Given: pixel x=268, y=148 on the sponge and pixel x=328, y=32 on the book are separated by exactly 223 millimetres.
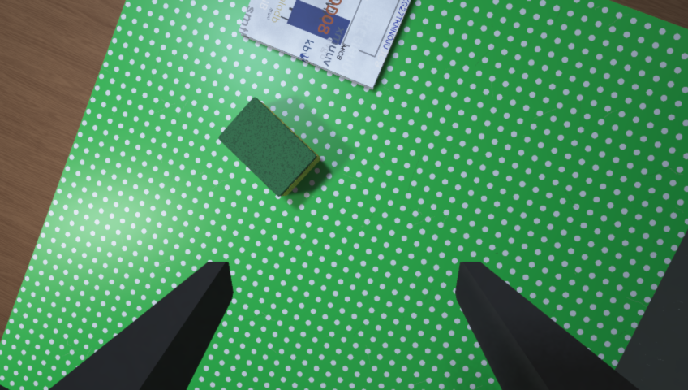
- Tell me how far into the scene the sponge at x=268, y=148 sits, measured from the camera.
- Depth: 488 millimetres.
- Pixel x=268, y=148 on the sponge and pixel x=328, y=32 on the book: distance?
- 223 millimetres, as you mentioned.
